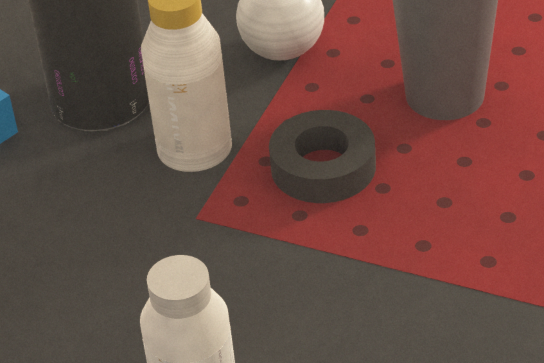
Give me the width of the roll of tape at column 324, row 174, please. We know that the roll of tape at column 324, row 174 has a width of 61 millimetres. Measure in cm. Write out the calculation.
True size = 6.1 cm (from the question)
So the width is 6.1 cm.
